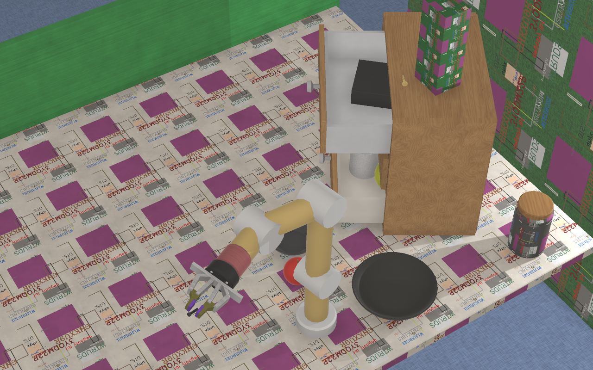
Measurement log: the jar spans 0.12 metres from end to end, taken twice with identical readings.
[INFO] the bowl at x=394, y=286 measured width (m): 0.14
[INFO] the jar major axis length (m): 0.12
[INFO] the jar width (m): 0.06
